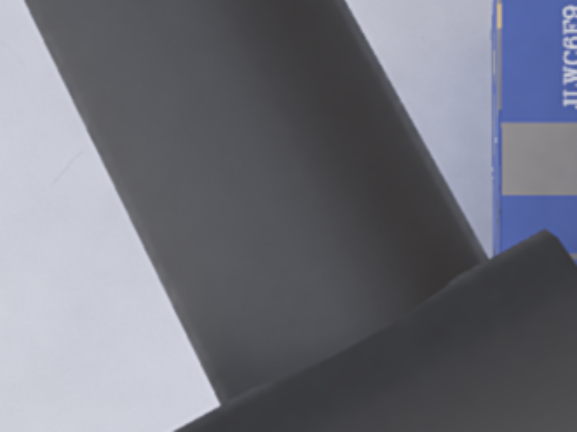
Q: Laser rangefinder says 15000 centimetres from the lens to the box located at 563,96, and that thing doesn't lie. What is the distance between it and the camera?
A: That 15000 centimetres doesn't fit this picture. I'd estimate 111.1 centimetres.
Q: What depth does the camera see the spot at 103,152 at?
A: Around 81.6 centimetres.
